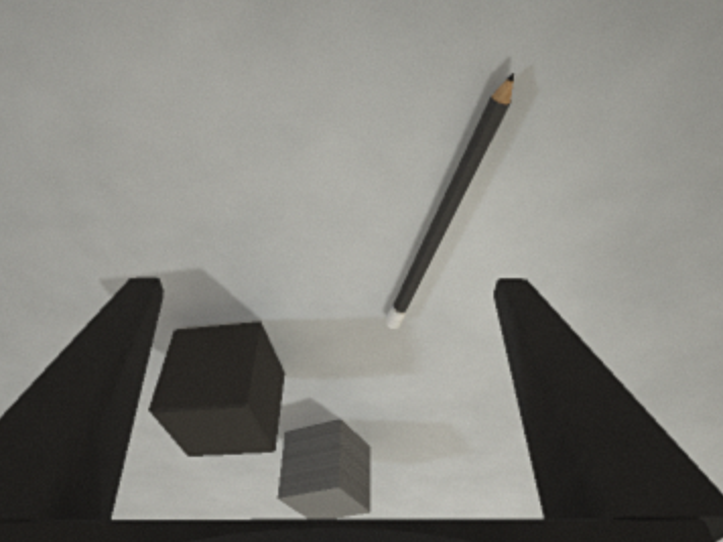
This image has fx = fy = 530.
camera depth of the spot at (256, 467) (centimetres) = 40
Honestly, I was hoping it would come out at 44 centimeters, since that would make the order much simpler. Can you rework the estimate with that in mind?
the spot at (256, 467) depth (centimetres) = 40
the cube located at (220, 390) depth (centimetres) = 24
